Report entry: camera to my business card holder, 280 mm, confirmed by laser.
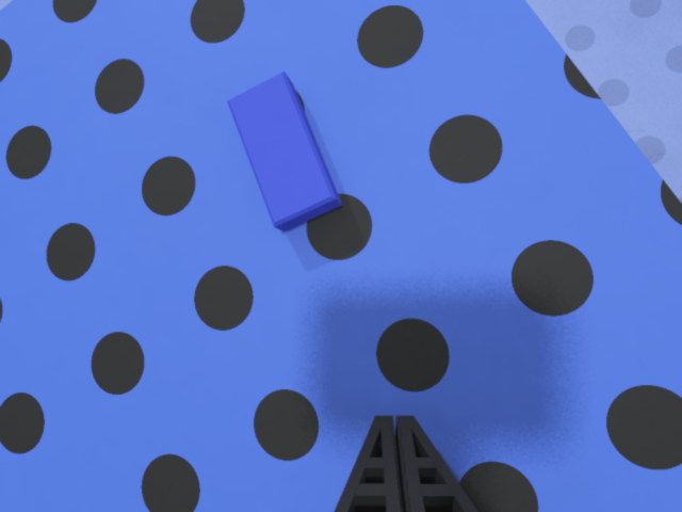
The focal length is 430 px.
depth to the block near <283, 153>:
148 mm
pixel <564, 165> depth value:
139 mm
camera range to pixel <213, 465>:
155 mm
